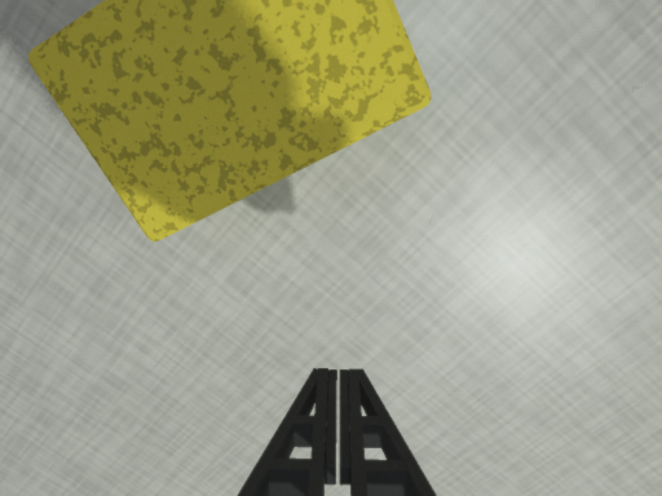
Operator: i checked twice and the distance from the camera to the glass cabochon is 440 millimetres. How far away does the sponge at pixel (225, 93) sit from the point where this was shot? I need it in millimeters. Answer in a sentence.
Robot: The range from the camera to the sponge at pixel (225, 93) is 128 millimetres.
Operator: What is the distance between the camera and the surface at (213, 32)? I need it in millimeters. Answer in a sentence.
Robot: Seen from the camera, the surface at (213, 32) lies at a depth of 123 millimetres.
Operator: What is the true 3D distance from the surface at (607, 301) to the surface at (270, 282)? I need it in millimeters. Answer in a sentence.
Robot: The distance from the surface at (607, 301) to the surface at (270, 282) is 136 millimetres.
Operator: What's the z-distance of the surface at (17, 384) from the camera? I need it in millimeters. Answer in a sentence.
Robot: The surface at (17, 384) is at a depth of 216 millimetres.
